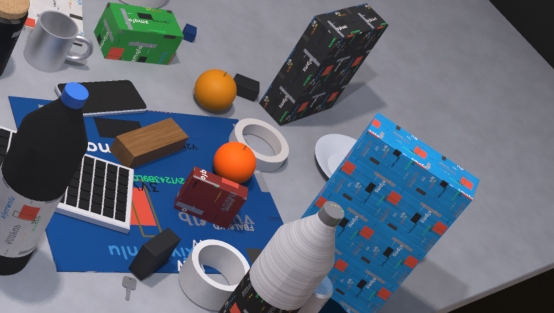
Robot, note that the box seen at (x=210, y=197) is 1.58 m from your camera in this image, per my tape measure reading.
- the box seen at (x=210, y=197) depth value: 1.58 m
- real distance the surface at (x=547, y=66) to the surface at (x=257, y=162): 0.96 m
